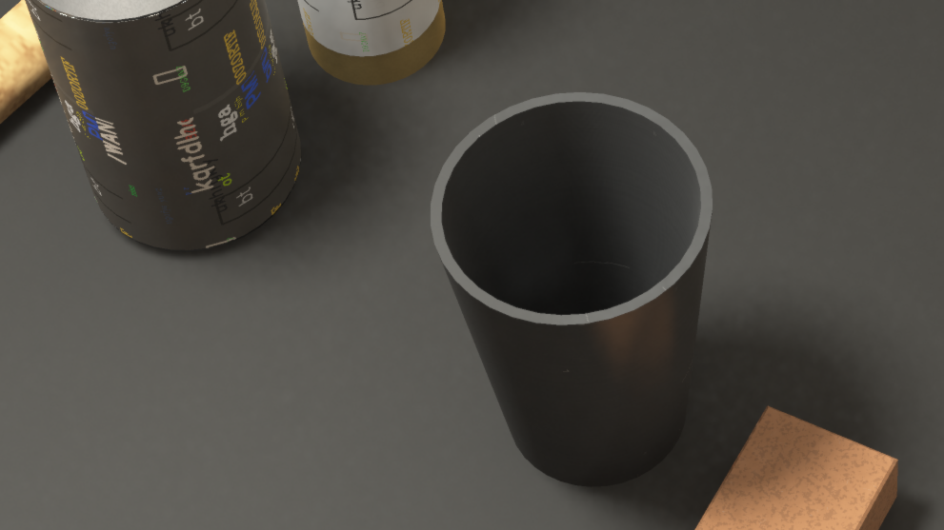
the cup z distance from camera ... 88 cm.
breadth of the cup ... 7 cm.
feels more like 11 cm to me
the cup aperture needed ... 7 cm.
